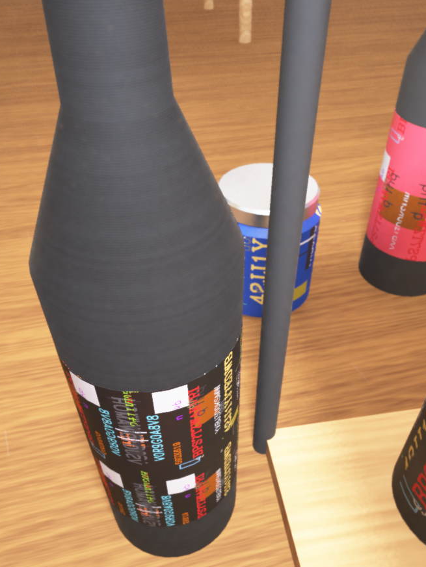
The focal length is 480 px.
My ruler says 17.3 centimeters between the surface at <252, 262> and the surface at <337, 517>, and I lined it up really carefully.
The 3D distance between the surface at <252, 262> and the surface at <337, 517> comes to 17.3 centimeters.
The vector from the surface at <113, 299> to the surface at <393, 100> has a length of 75.8 centimeters.
